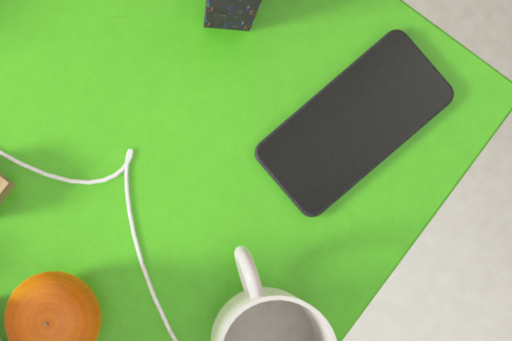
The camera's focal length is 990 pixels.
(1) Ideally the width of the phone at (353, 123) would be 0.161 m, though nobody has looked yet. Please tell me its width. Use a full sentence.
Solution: Edge to edge, the phone at (353, 123) spans 0.073 m.
